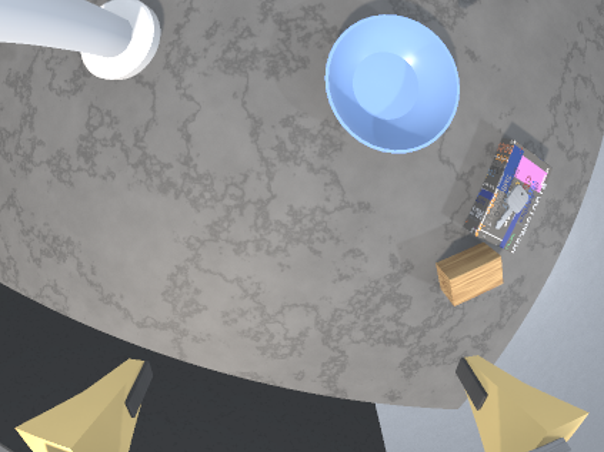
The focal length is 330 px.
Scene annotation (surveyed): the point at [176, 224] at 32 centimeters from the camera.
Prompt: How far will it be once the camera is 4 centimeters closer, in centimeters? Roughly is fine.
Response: 28 centimeters

